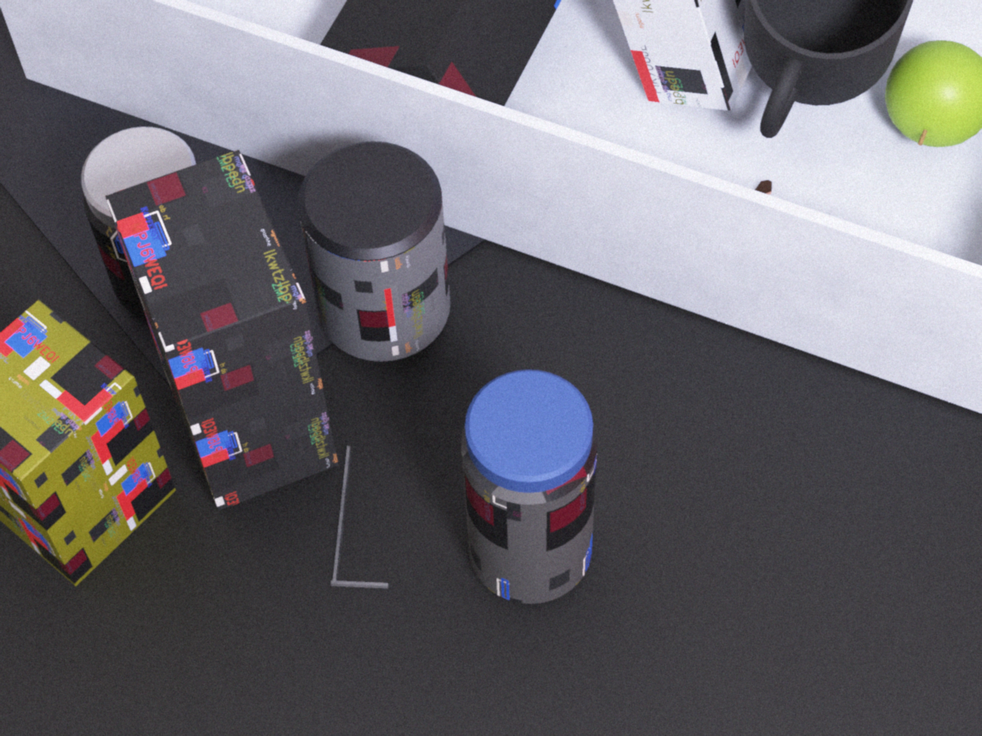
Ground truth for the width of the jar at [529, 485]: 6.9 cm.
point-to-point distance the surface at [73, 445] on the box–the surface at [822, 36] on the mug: 55 cm
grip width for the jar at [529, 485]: 6.9 cm
